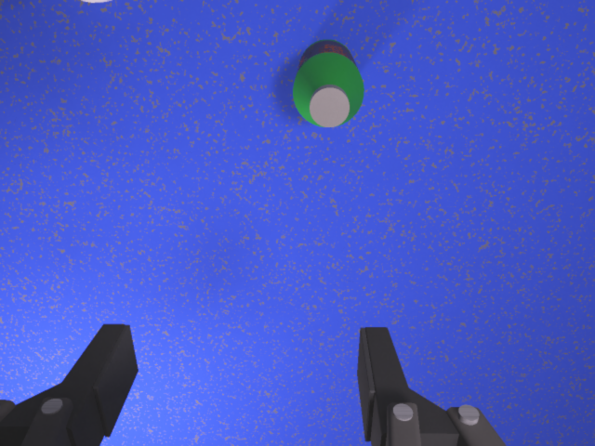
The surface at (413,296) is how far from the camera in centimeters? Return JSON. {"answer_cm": 67.2}
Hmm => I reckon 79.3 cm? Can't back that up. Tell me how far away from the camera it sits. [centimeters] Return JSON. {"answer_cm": 67.2}
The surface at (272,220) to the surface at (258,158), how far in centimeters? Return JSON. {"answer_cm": 8.4}
